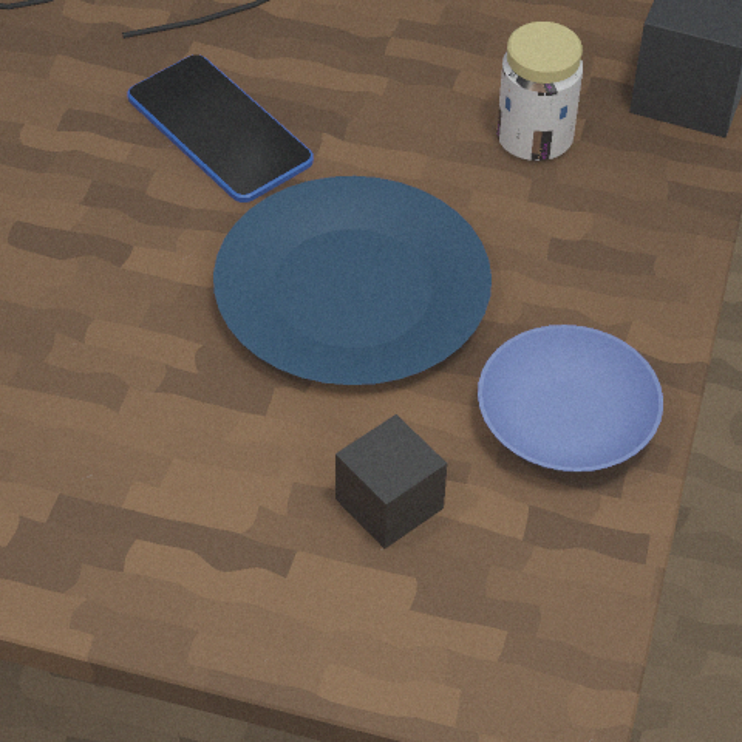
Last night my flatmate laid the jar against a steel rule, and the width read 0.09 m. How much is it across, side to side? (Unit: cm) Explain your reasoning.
Physical span ≈ 9.0 cm (your figure)
Answer: 9.0 cm
